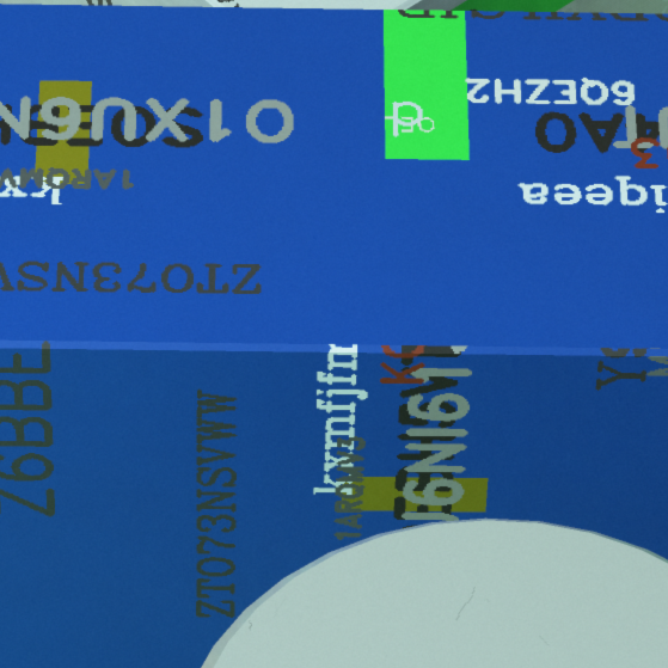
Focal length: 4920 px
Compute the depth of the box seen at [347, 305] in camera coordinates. 70.4 cm from the camera.
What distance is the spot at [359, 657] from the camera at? Looks like 60.3 cm.
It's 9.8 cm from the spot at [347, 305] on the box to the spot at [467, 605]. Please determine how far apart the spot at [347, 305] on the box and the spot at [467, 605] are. 9.8 cm
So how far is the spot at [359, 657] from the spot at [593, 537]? 3.4 cm
